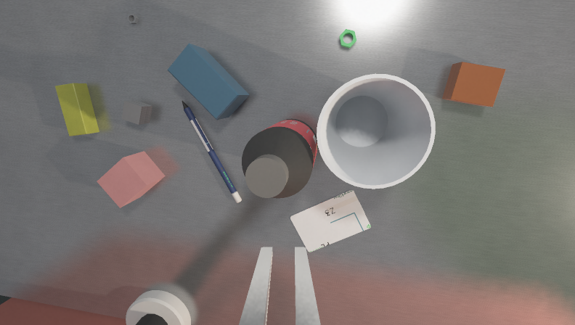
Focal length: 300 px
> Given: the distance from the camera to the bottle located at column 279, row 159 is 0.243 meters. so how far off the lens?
0.243 meters
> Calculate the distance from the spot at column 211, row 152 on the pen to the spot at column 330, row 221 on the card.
About 0.185 meters
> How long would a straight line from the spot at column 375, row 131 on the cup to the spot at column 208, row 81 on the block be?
About 0.208 meters
